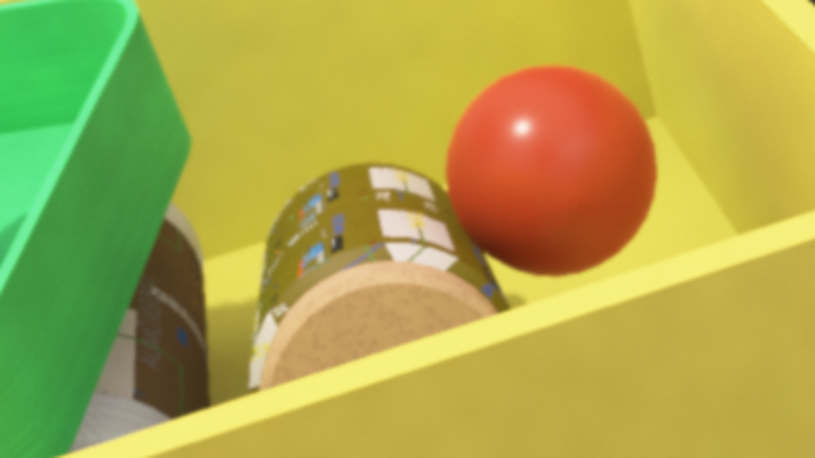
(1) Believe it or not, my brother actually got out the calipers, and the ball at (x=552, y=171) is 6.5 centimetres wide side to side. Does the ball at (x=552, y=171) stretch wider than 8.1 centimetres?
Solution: No.
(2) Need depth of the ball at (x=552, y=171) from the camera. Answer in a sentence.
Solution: That's 48.9 centimetres.
